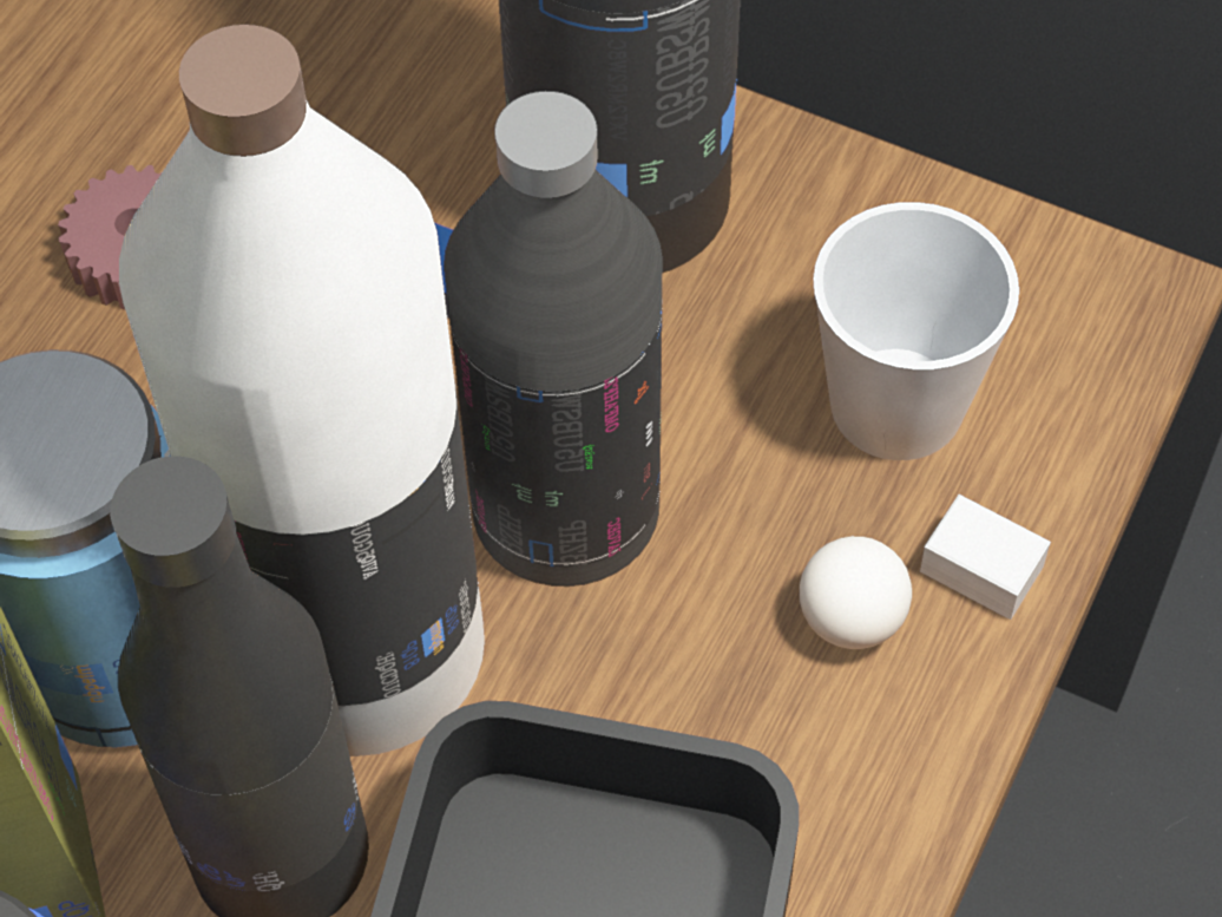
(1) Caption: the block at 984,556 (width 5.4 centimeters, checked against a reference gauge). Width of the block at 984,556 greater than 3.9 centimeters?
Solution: Yes.
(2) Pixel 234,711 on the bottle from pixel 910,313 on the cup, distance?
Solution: Roughly 46.5 centimeters.
